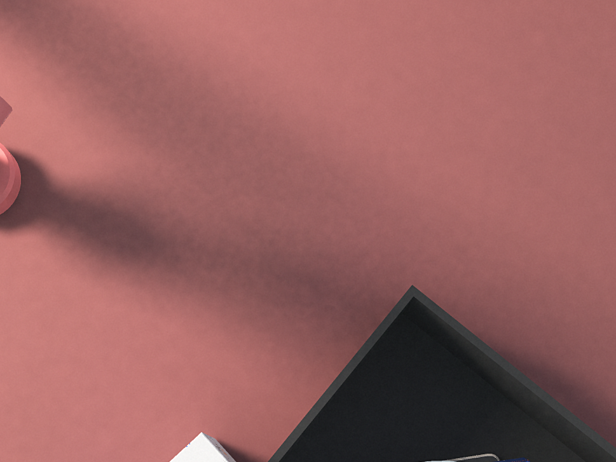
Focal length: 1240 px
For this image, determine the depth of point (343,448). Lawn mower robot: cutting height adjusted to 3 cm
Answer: Close to 116.8 cm.
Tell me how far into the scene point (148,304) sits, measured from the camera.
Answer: The camera is 119.6 cm from point (148,304).
